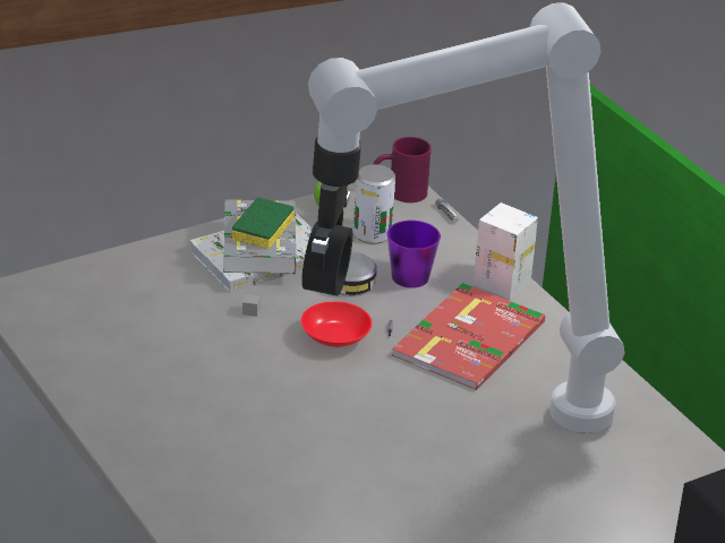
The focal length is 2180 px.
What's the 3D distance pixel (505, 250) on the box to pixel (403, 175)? 1.1 ft
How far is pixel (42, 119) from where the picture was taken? 18.7 ft
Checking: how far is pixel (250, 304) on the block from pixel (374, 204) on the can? 1 ft
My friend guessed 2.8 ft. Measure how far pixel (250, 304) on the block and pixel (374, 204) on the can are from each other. 1 ft
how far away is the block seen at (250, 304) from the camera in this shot 11.4 ft
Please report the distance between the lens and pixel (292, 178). 18.2 ft
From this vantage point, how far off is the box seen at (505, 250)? 11.6 ft
